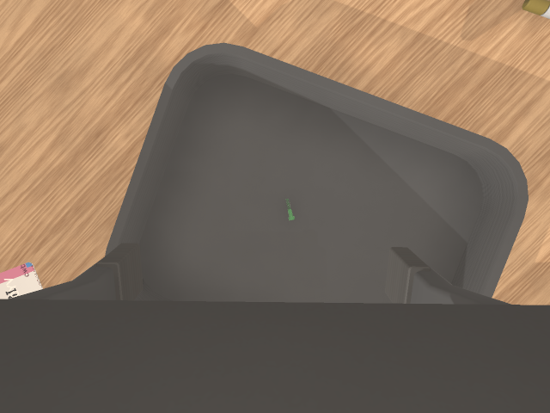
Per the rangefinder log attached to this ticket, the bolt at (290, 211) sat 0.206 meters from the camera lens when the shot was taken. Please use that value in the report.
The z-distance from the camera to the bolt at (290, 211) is 0.206 meters.
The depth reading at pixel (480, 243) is 0.195 meters.
